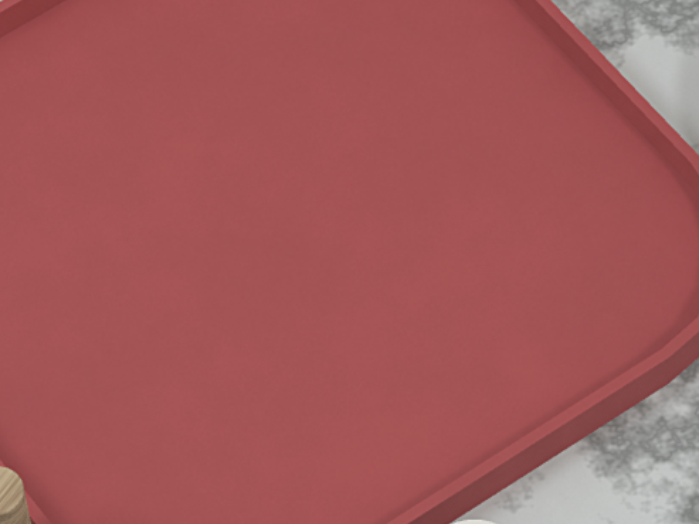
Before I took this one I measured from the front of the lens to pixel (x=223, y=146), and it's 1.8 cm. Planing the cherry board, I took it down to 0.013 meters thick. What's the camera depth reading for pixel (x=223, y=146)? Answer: It looks closer to 1.8 meters, so I'd double-check that 1.8 cm.
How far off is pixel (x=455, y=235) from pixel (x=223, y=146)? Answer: Just about 0.1 meters.
